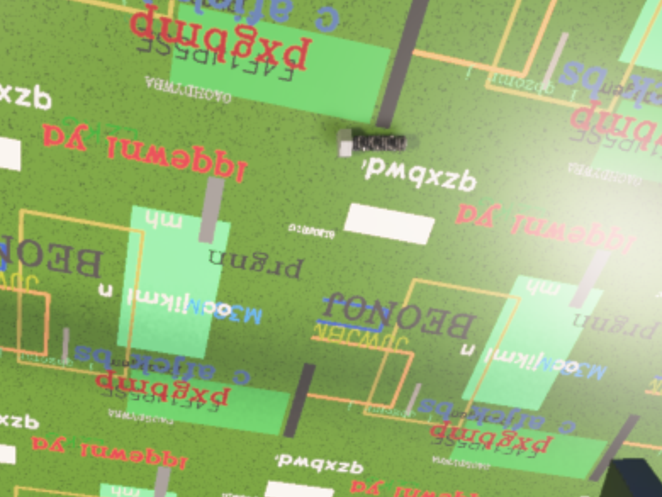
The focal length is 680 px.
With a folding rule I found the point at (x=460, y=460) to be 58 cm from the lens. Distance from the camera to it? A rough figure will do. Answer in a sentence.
Measured from the camera, the point at (x=460, y=460) is 58 cm away.
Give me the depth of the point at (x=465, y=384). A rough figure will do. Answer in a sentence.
The point at (x=465, y=384) sits 54 cm from the camera.
